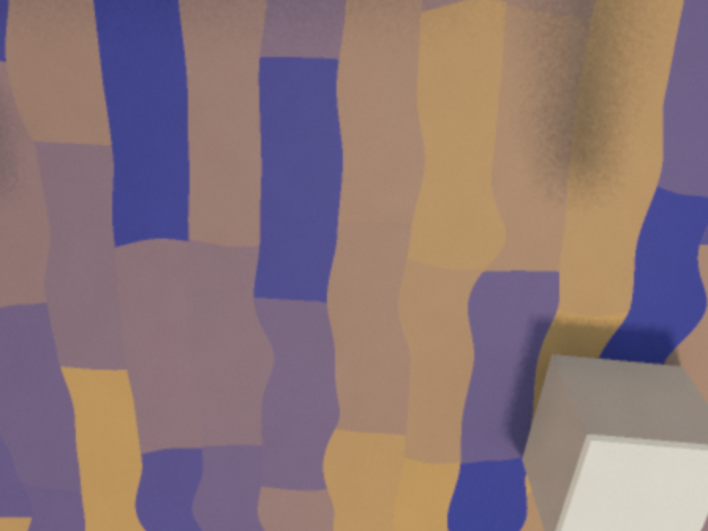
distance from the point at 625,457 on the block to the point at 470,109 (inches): 3.1
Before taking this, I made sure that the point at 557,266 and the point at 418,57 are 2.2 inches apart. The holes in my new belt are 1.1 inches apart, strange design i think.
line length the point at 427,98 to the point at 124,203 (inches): 2.6
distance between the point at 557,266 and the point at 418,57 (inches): 2.2
